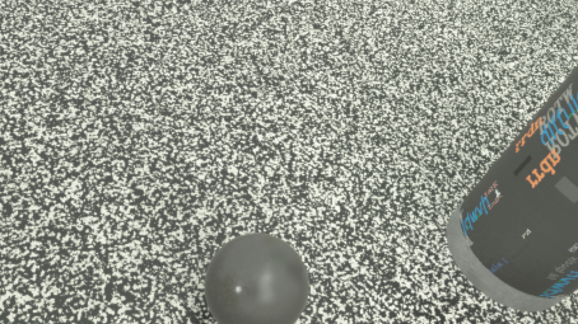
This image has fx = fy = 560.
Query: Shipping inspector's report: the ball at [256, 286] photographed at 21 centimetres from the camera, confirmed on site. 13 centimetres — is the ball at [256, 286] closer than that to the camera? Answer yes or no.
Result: No
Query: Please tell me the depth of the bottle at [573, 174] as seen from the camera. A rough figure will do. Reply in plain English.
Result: The depth is 23 centimetres.
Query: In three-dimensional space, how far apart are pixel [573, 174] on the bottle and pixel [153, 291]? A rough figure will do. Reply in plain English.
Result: 18 centimetres
